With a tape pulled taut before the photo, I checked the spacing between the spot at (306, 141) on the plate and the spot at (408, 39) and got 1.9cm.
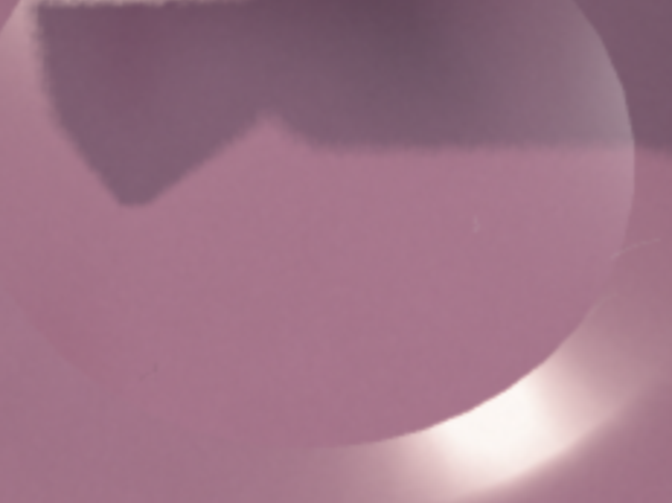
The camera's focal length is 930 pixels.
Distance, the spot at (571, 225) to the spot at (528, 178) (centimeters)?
1

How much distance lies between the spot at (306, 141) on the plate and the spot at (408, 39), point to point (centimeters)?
1.9

